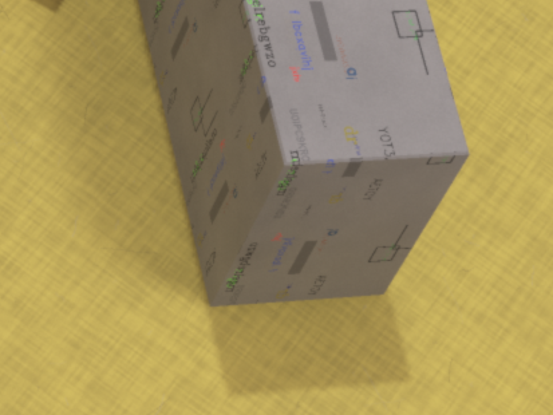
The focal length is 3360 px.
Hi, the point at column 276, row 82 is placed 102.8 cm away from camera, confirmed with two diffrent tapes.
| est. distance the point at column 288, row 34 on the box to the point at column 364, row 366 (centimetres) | 12.2 |
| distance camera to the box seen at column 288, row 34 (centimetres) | 103.8 |
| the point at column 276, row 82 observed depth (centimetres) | 102.8 |
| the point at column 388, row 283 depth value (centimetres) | 110.2 |
